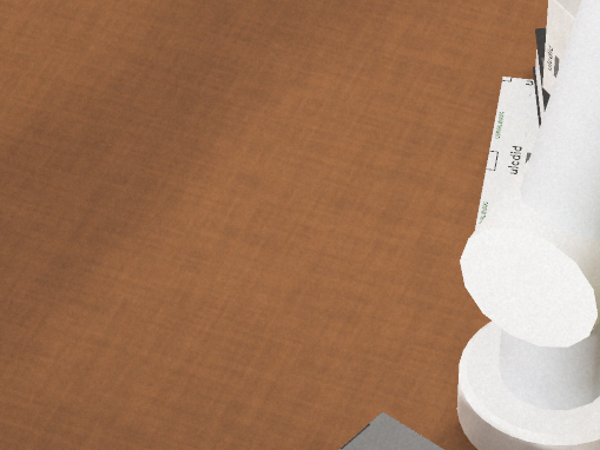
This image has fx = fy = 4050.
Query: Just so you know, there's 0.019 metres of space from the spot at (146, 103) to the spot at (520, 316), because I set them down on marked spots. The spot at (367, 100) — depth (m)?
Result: Approx. 2.43 metres.
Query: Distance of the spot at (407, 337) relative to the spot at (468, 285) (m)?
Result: Approx. 0.15 metres.
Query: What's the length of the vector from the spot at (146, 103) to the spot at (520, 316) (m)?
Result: It looks closer to 0.37 metres, so I'd double-check that 0.019 metres.
